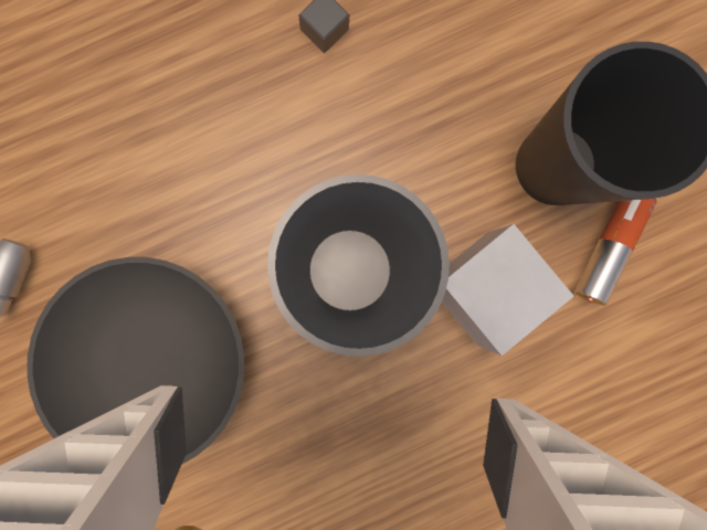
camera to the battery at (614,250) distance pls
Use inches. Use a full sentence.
The range from the camera to the battery at (614,250) is 12.3 in.
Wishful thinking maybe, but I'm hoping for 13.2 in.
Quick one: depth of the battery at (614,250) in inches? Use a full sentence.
The distance from the camera to the battery at (614,250) is 12.3 in.
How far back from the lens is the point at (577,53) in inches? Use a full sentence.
The point at (577,53) sits 13.2 in from the camera.
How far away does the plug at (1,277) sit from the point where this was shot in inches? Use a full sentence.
The camera is separated from the plug at (1,277) by 11.6 in.
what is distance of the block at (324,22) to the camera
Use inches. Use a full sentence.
The depth of the block at (324,22) is 12.1 in.
